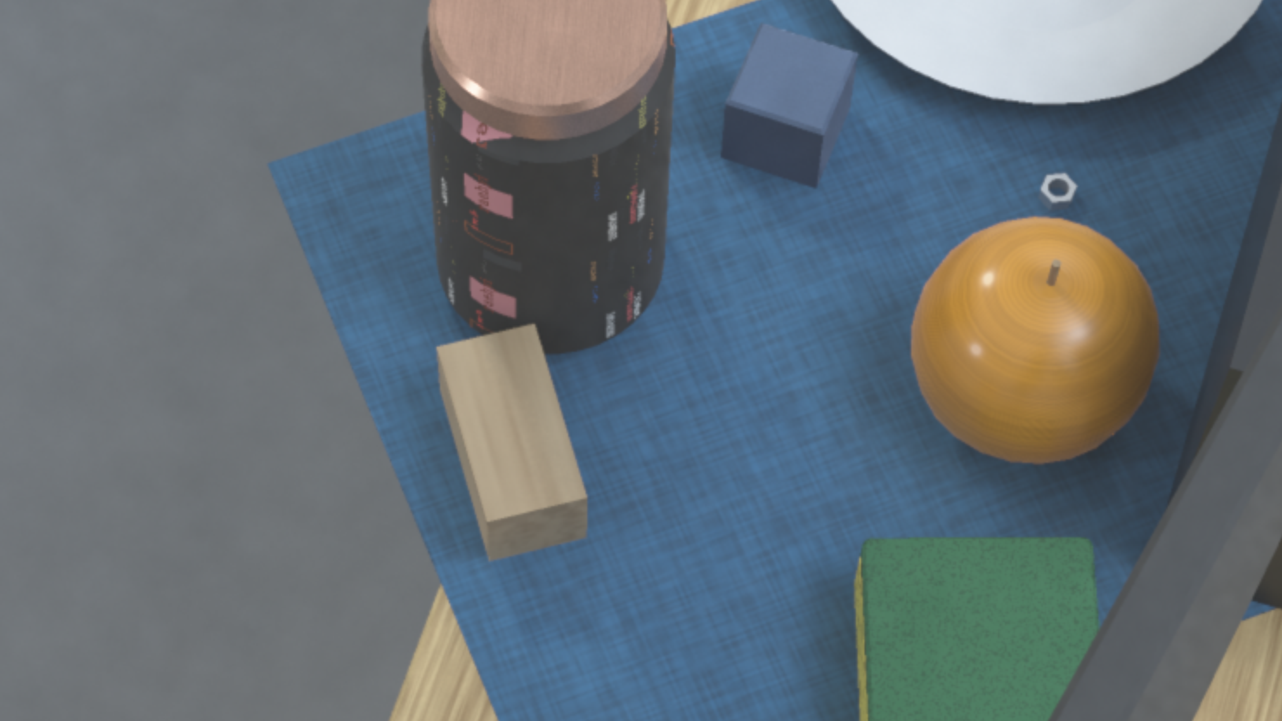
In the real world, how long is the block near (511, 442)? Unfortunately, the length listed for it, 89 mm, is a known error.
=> 64 mm
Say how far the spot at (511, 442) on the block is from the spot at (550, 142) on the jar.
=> 98 mm
